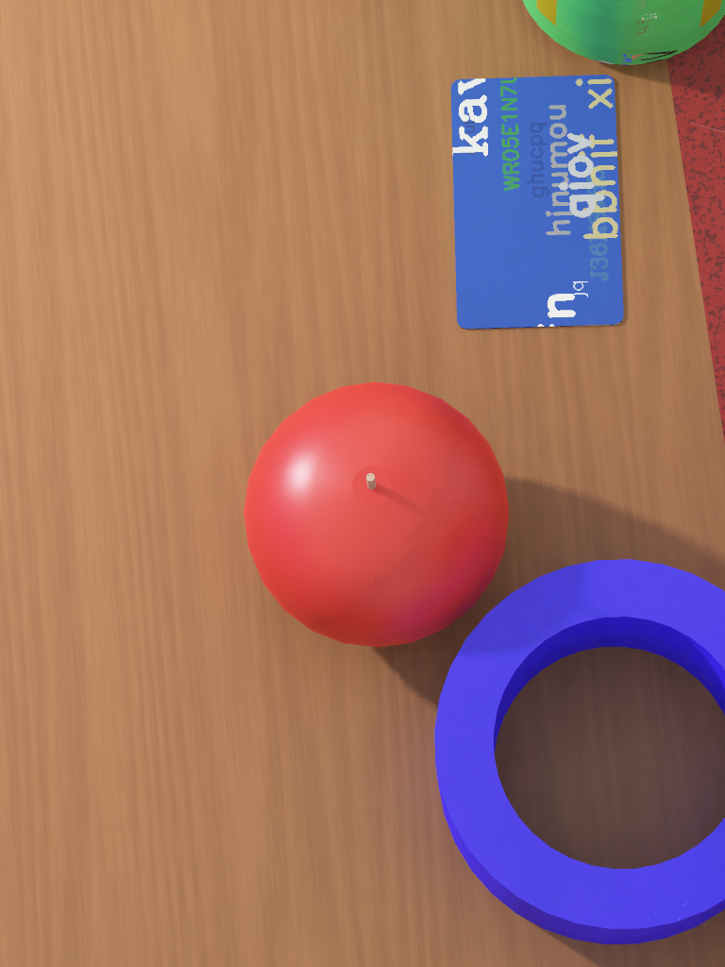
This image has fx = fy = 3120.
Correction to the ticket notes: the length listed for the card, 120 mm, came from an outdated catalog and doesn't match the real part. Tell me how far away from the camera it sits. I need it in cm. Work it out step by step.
Real span ≈ 8.6 cm
Edges: (532, 76), (540, 327)
Span in the image = √((540 − 532)² + (327 − 76)²) = 251 px
Distance from the camera = focal length × real span ÷ span in the image = 3120 × 8.6 ÷ 251 = 106.9 cm
